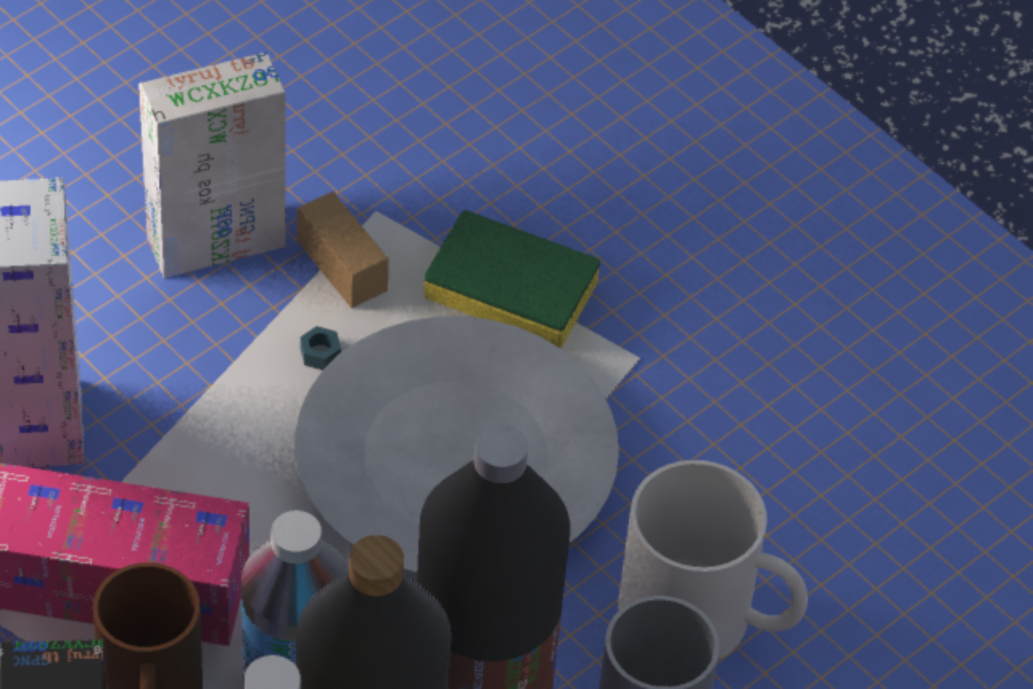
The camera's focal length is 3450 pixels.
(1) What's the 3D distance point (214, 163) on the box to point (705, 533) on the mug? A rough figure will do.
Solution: 0.4 m
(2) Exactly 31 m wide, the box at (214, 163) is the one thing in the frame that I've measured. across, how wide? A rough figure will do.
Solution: 31 m can't be right. It looks like about 0.1 m.
